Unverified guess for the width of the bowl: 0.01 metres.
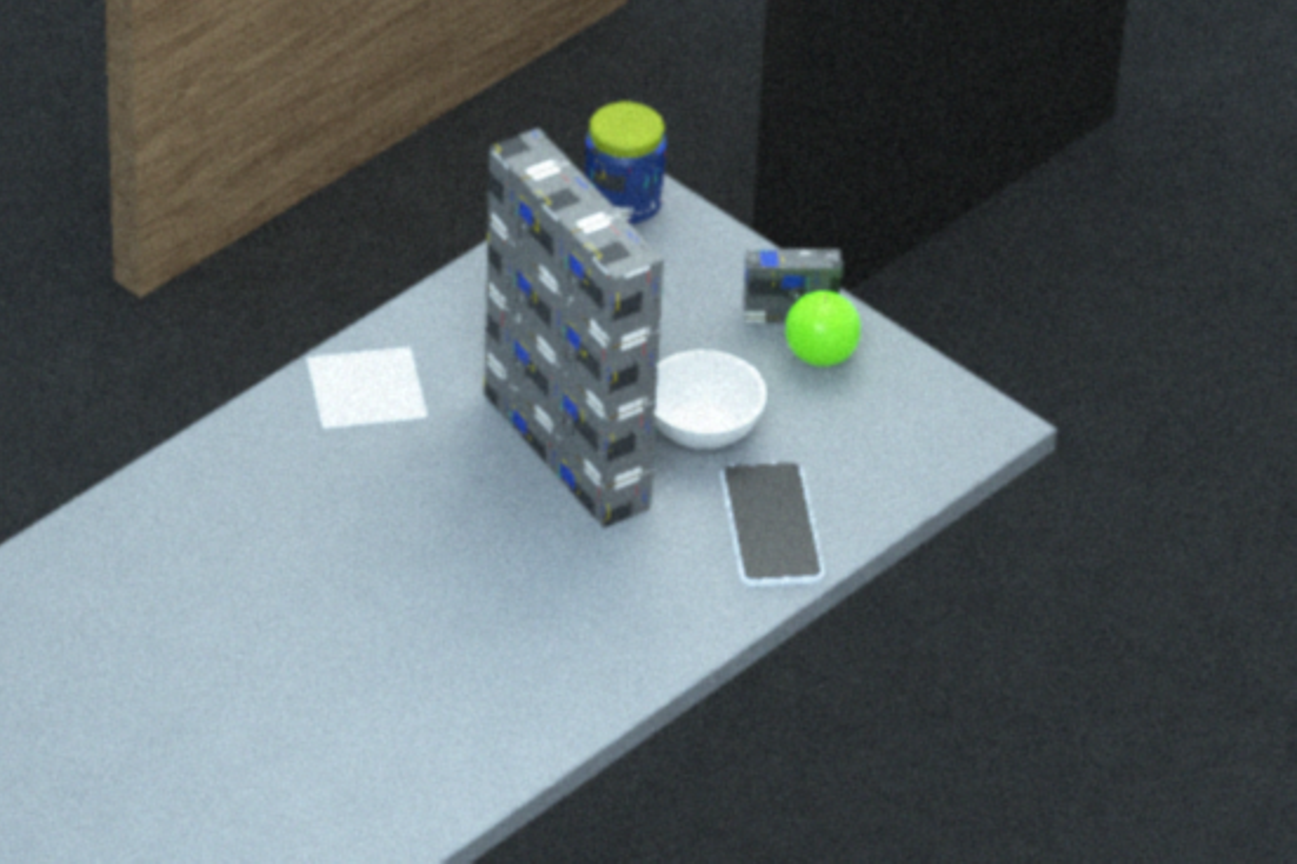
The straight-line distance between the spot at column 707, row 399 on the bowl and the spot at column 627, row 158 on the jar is 0.28 metres.
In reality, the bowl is 0.1 metres wide.
